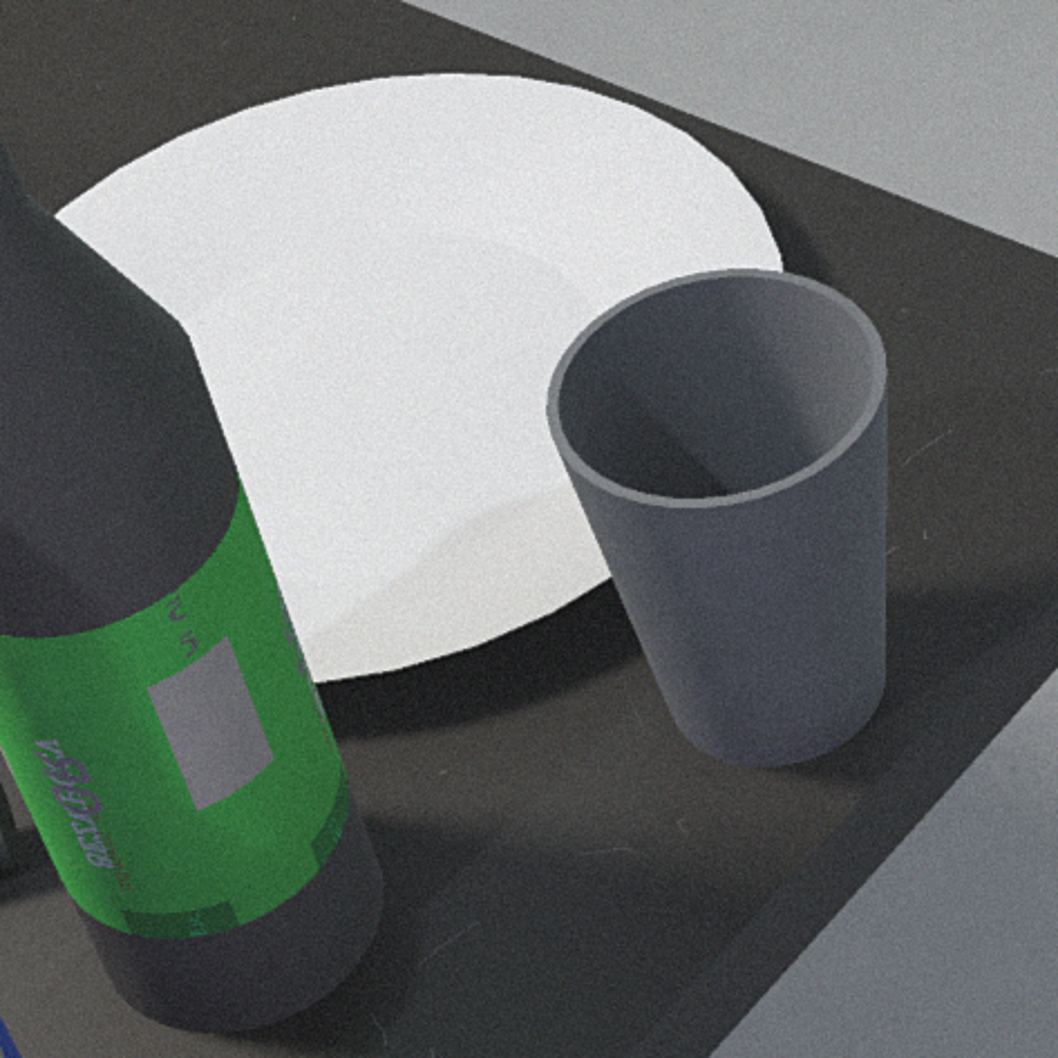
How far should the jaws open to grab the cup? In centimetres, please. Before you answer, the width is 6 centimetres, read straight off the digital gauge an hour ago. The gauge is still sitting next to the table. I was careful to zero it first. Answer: 6 centimeters
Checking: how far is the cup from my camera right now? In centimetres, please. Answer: 66 centimeters
